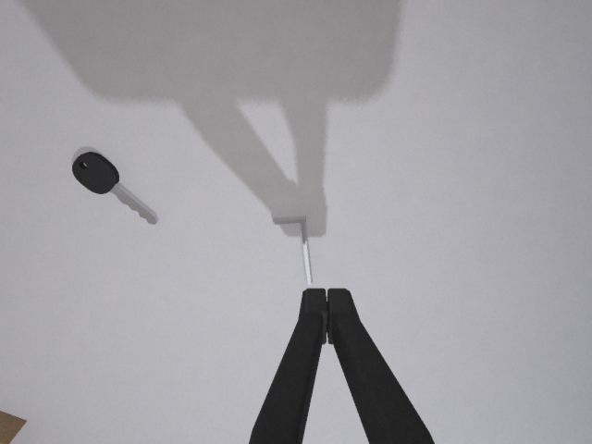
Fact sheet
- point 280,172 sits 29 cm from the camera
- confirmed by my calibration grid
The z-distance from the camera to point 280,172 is 29 cm.
